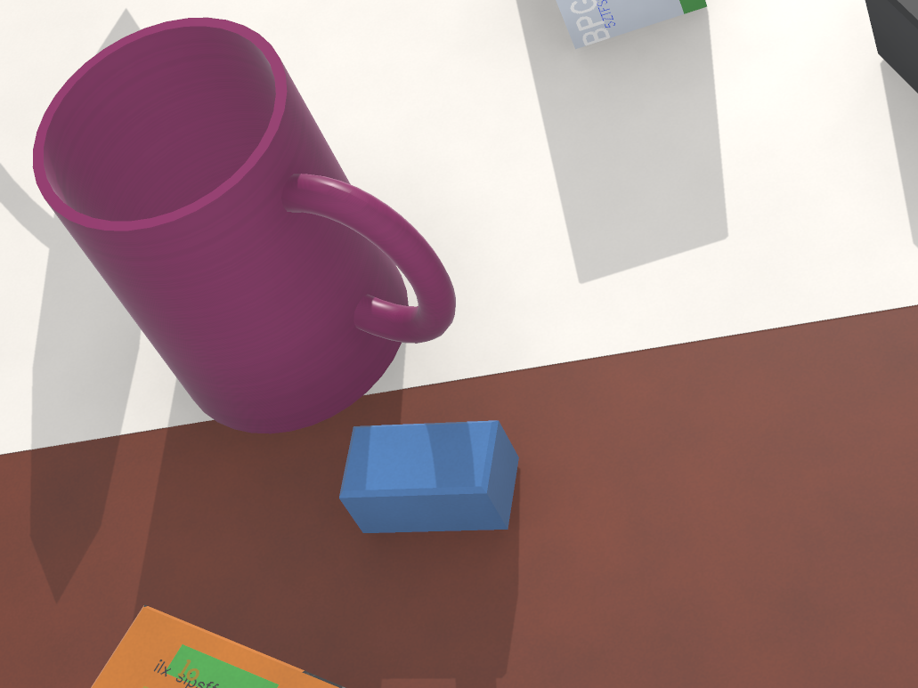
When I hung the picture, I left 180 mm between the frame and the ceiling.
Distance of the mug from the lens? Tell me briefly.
About 579 mm.

